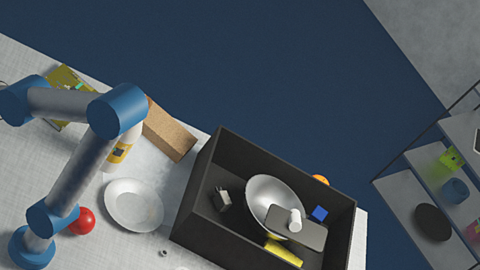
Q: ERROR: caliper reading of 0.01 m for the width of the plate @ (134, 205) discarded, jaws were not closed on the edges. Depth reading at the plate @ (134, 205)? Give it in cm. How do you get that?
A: Real size ≈ 14.9 cm
Edges: (105, 190), (163, 219)
Size in the image = √((163 - 105)² + (219 - 190)²) = 65 px
Focal length ≈ 850 px
Distance from the camera = focal length × real size / size in the image = 850 × 14.9 / 65 = 194.8 cm
